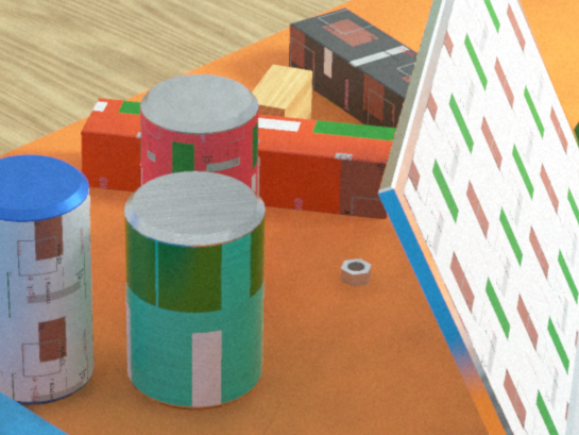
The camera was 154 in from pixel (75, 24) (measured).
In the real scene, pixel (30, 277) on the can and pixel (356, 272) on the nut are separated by 10.7 in, point to point.
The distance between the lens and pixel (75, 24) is 154 in.
